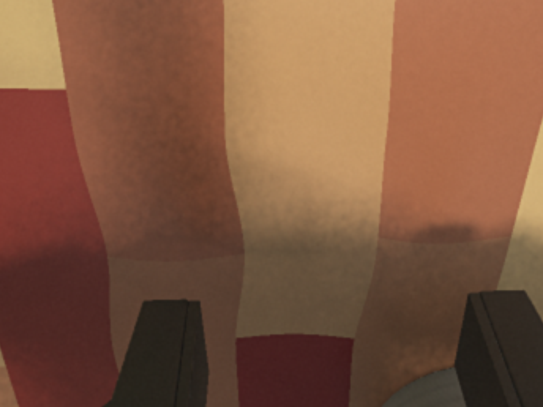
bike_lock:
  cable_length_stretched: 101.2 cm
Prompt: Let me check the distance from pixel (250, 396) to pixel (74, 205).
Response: 7.4 cm.

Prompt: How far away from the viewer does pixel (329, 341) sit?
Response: 17.2 cm.

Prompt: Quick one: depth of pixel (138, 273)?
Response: 15.9 cm.

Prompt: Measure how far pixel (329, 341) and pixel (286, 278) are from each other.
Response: 2.4 cm.

